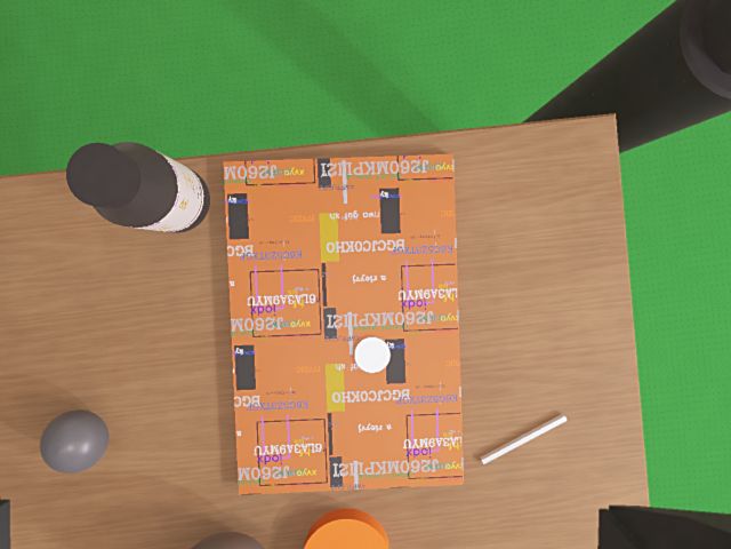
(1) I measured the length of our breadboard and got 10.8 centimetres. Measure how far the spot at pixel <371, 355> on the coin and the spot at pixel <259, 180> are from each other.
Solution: about 13.8 centimetres
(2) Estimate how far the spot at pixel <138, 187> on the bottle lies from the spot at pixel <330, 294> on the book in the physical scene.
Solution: about 14.2 centimetres
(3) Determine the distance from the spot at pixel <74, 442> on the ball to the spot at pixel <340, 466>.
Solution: about 16.8 centimetres
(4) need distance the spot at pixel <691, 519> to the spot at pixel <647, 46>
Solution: about 41.2 centimetres
